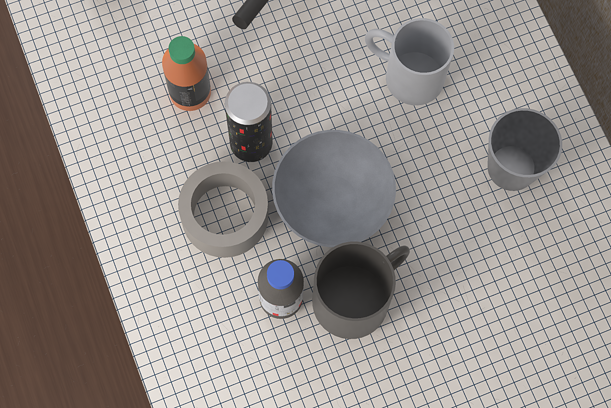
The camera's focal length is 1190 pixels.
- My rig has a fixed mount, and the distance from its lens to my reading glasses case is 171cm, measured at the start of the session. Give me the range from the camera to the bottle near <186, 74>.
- 140cm.
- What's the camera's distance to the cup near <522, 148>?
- 148cm.
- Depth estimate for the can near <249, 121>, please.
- 135cm.
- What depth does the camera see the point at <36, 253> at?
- 212cm.
